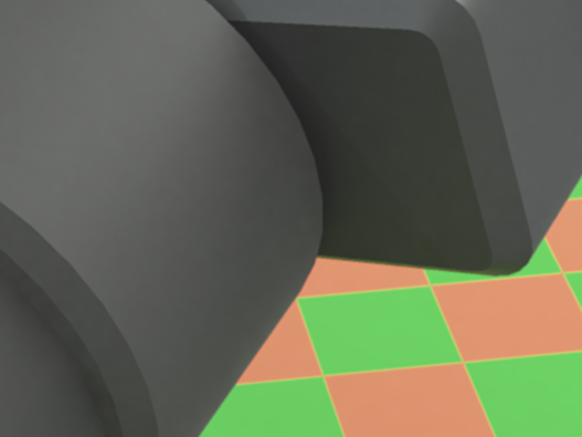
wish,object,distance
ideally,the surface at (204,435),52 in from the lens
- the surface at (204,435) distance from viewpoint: 22.6 in.
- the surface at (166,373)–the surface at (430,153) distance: 1.8 in.
